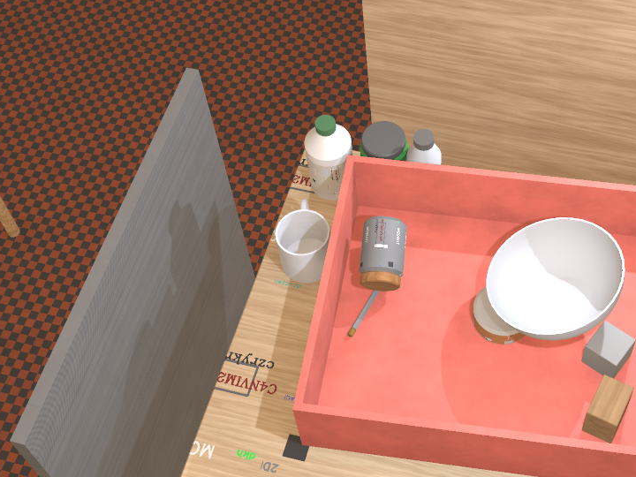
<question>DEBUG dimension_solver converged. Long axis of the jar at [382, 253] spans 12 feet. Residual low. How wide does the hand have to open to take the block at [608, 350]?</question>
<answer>about 0.2 feet</answer>
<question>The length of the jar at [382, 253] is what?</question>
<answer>That 12 feet doesn't fit this picture. I'd estimate 0.3 feet.</answer>
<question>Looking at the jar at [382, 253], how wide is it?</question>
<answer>about 0.2 feet</answer>
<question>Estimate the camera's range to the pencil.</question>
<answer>about 5.3 feet</answer>
